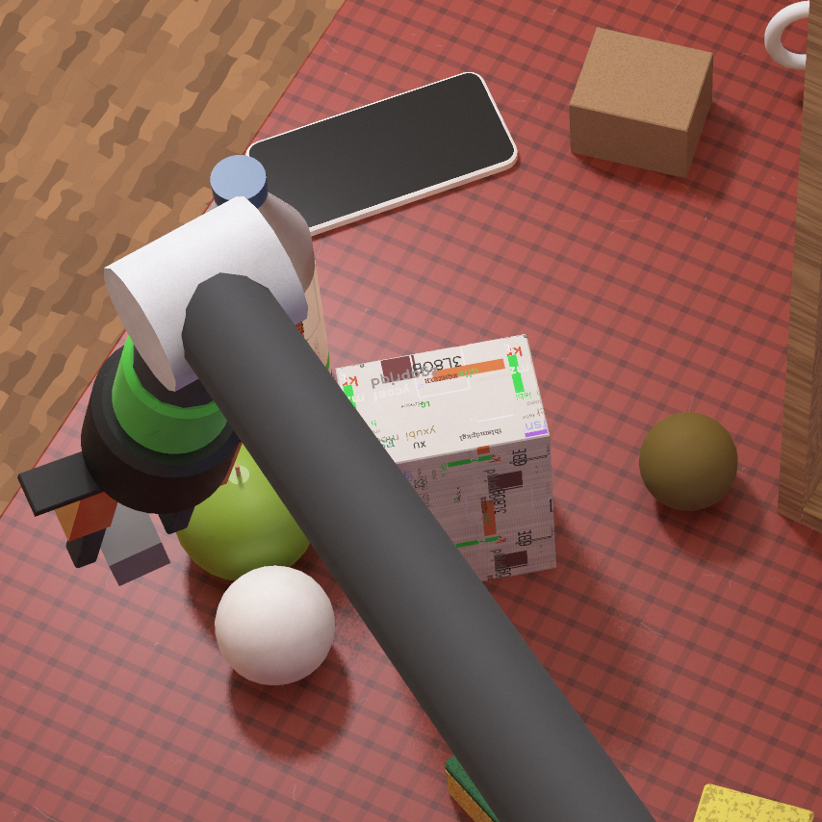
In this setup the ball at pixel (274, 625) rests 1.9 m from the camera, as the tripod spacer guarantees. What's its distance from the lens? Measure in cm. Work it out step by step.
Distance from the camera ~ 190.0 cm (from the question)
No estimate is needed, so the answer is 190.0 cm.
